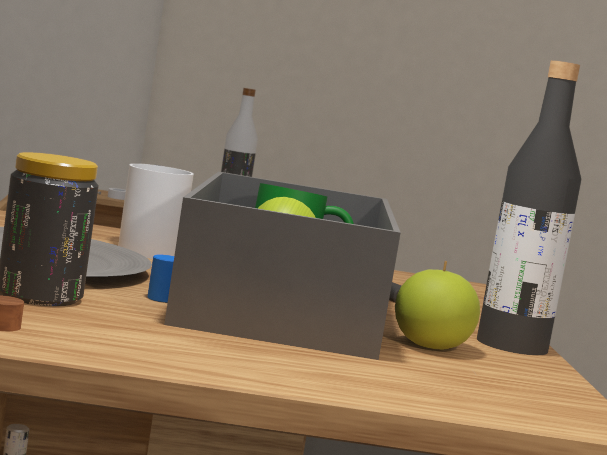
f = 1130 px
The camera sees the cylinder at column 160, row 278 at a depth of 113 cm.
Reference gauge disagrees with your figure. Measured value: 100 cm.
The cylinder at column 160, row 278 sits 100 cm from the camera.
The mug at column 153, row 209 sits 120 cm from the camera.
